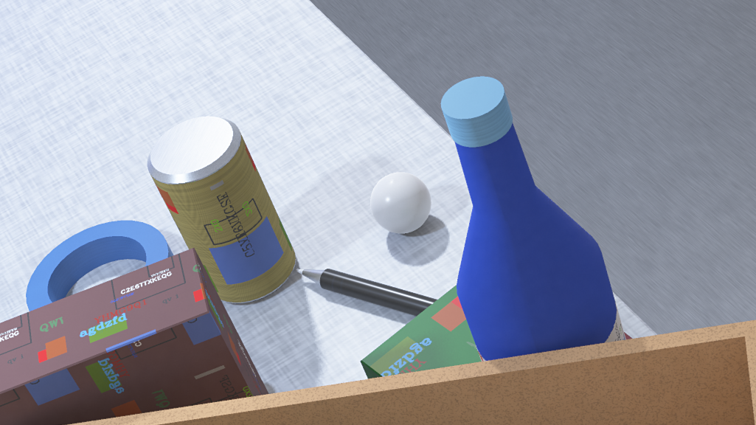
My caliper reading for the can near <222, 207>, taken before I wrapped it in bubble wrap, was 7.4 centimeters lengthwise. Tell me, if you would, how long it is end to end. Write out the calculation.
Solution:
Actual span ≈ 7.4 cm (from the question)
So the length is 7.4 cm.
